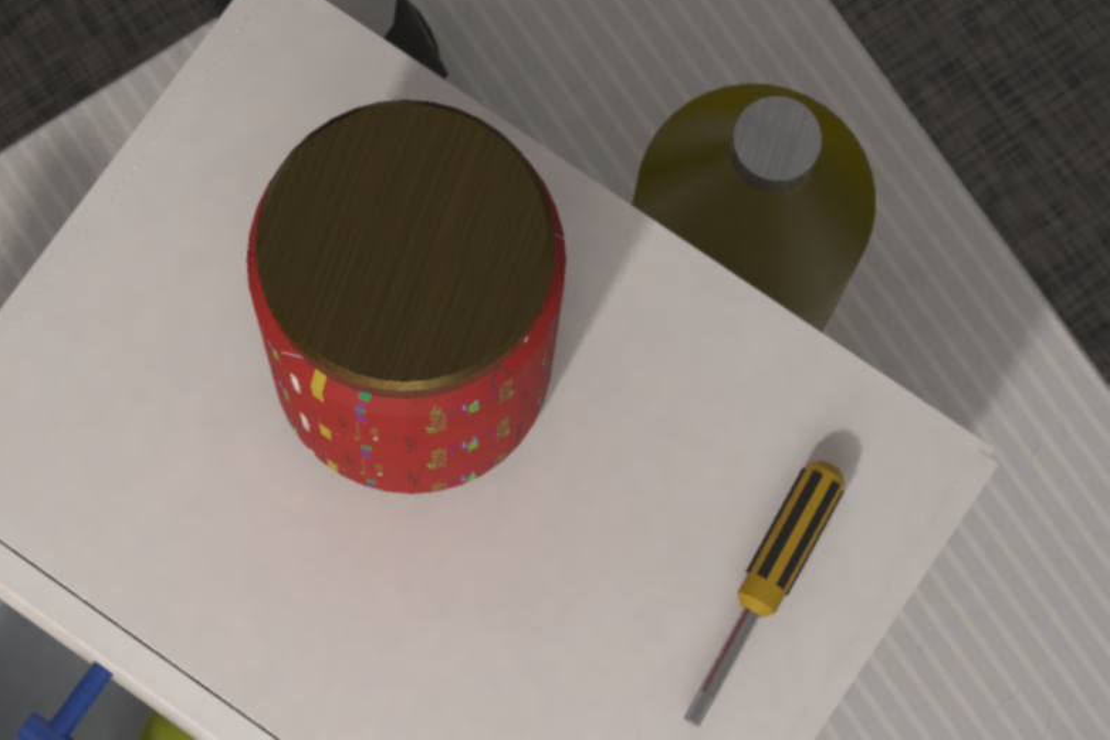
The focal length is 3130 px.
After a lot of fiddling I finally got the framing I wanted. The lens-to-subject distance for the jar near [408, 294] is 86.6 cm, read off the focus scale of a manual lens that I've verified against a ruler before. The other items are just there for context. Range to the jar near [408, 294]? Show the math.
Depth ≈ 86.6 cm (given)
No estimate is needed, so the answer is 86.6 cm.
